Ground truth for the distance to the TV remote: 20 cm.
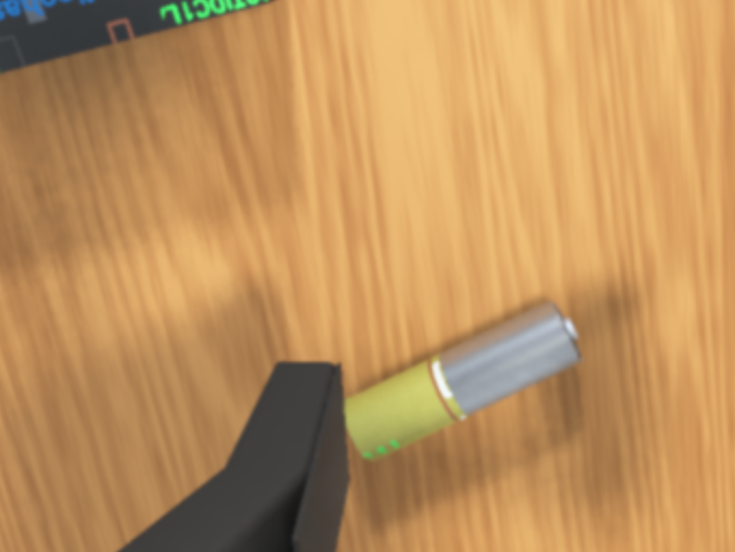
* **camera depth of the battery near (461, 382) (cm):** 19
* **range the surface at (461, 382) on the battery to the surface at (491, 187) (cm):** 4
